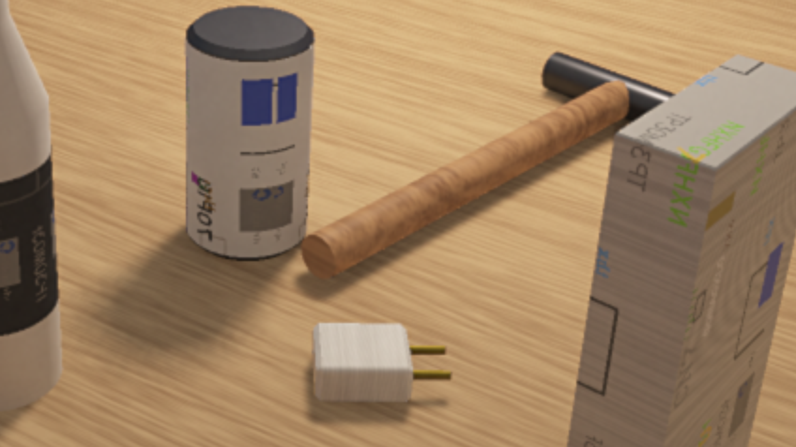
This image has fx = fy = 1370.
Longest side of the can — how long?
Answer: 132 mm
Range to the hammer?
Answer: 783 mm
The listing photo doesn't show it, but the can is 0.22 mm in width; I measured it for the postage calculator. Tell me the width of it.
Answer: Roughly 63 mm. The 0.22 mm figure must have the wrong number or unit.
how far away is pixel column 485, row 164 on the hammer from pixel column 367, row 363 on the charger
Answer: 202 mm
